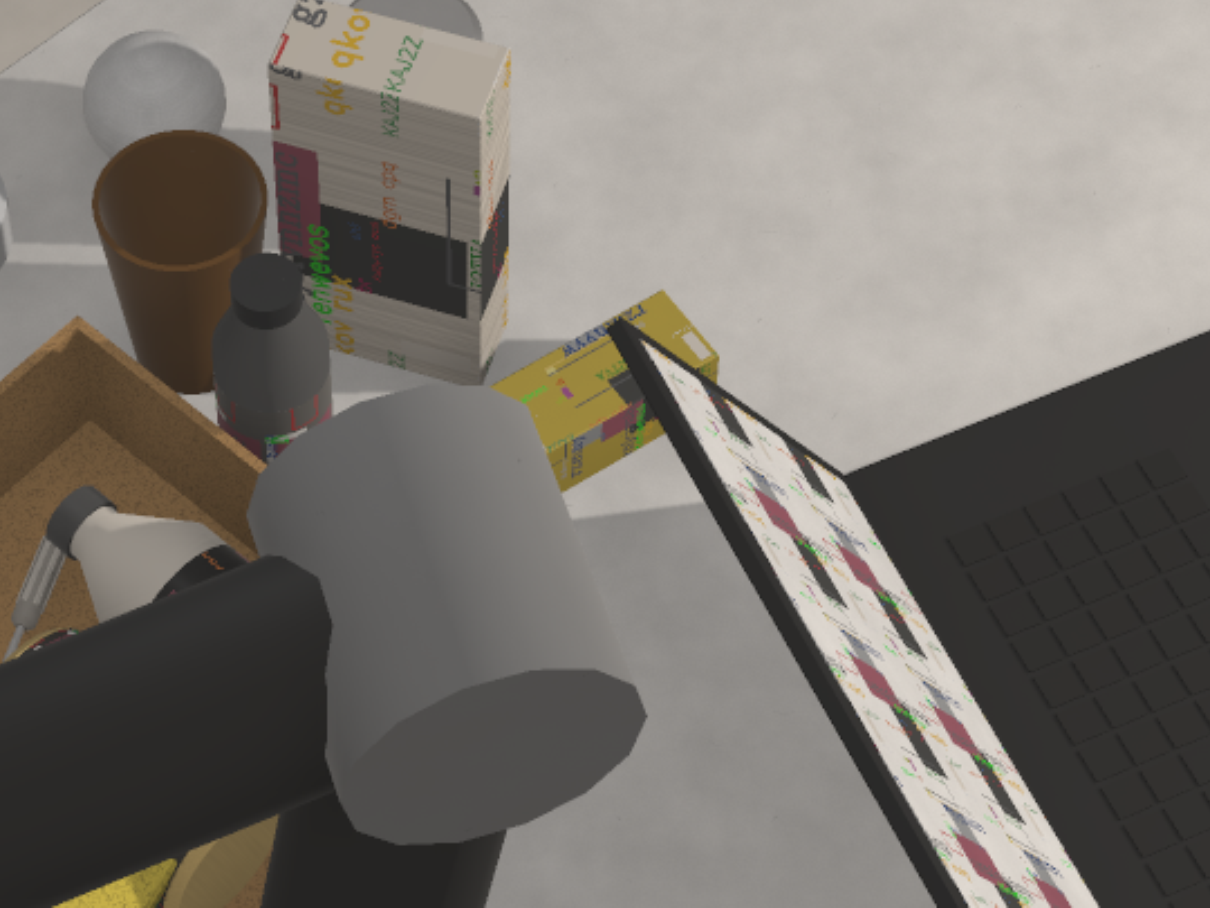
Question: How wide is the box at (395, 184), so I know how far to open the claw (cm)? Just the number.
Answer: 10

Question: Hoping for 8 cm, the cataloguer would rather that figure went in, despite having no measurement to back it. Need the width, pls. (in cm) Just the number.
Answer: 10

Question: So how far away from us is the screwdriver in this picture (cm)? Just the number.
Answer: 174

